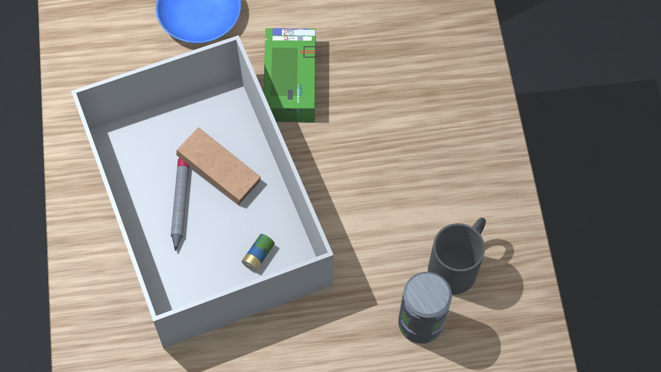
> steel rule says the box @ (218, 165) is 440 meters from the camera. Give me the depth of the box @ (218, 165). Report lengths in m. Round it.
440 meters can't be right. It looks like about 1.8 meters.
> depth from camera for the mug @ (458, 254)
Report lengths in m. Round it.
1.8 meters
